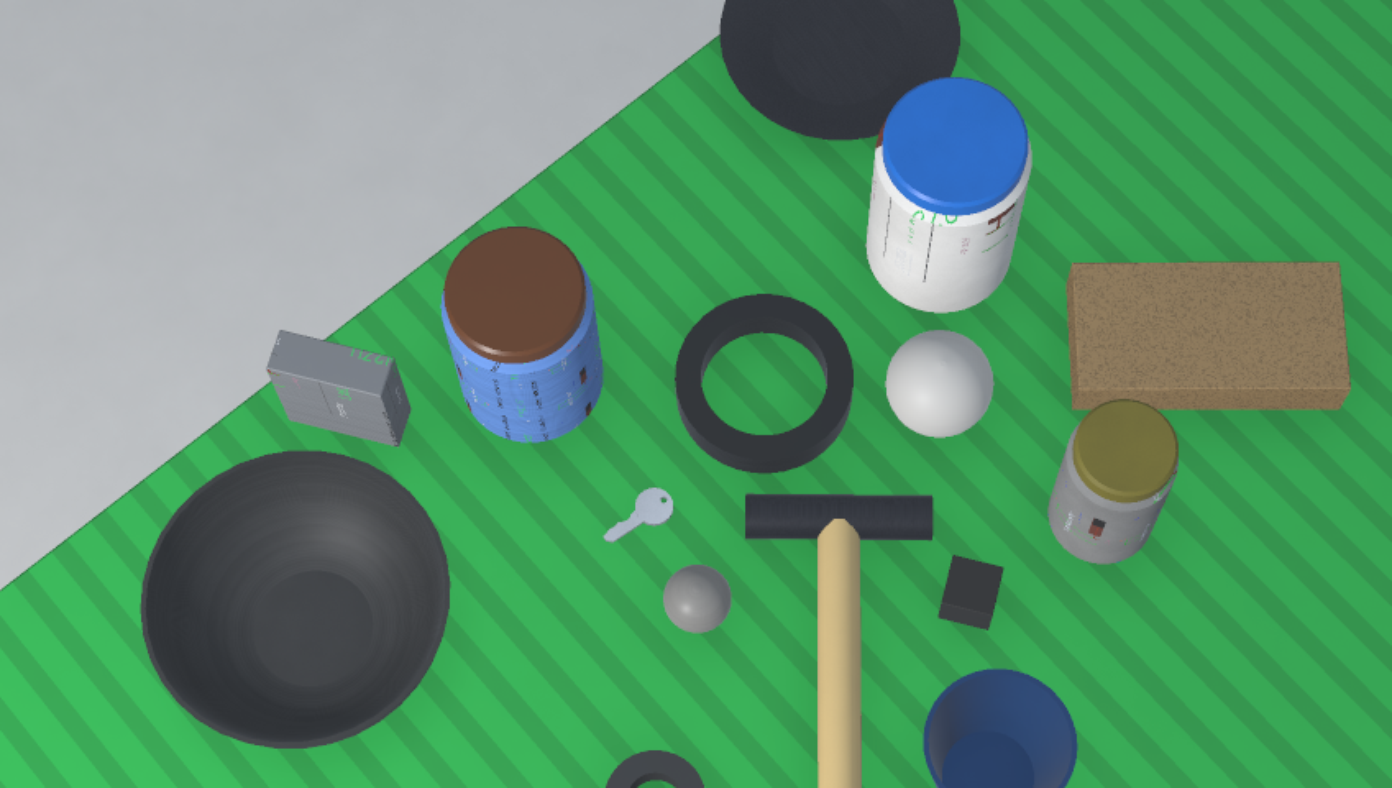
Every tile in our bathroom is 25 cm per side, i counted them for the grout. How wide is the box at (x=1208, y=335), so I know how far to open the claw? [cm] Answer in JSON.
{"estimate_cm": 9}
